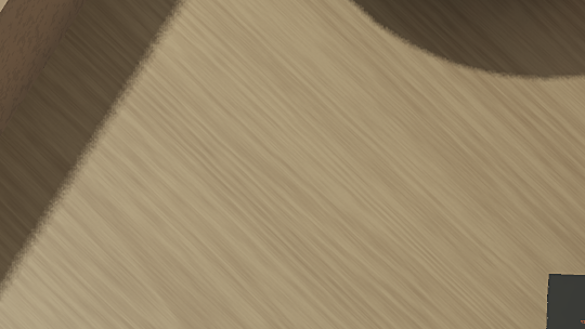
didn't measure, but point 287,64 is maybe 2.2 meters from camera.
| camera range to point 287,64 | 1.83 meters |
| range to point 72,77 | 1.83 meters |
